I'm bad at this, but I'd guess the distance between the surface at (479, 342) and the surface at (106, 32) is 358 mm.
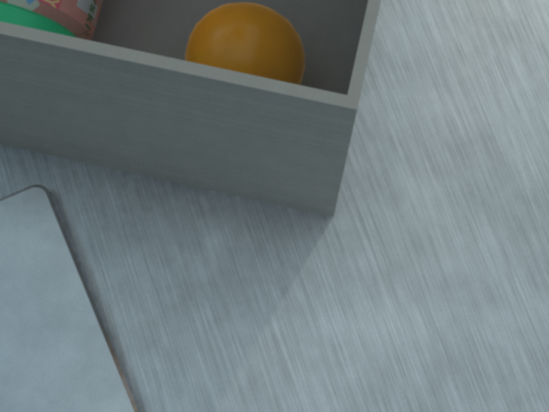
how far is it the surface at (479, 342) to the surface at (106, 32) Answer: Approx. 294 mm
